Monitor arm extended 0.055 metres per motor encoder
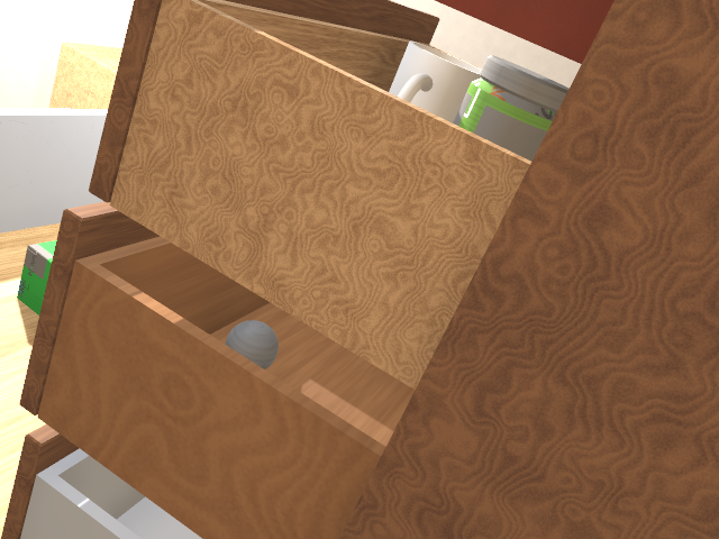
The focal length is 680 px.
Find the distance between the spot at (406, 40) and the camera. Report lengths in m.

0.532 m

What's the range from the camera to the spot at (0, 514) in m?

0.483 m

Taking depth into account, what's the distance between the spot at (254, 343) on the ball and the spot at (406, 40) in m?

0.263 m

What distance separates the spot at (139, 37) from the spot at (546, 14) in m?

0.168 m

